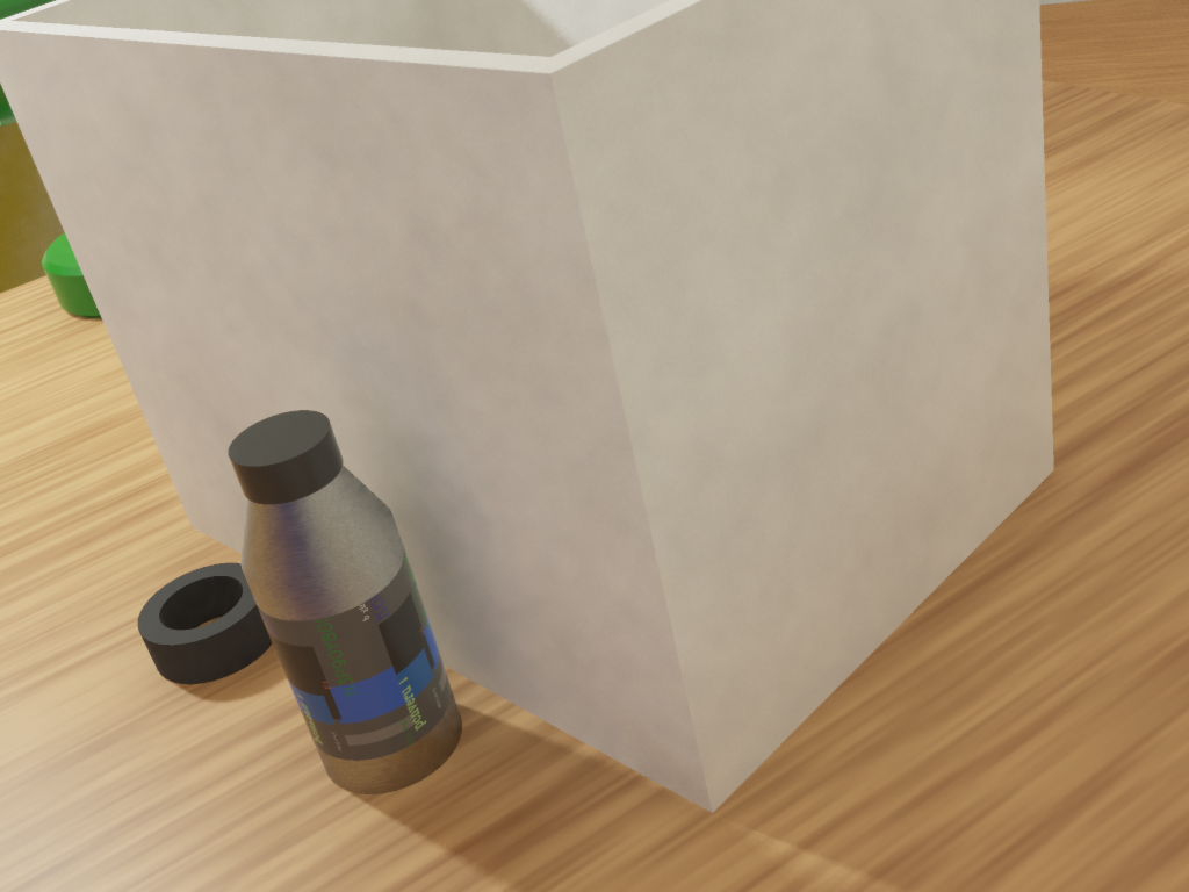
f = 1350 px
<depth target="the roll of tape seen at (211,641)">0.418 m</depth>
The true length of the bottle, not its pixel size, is 0.107 m.
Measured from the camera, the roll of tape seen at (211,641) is 0.418 m away.
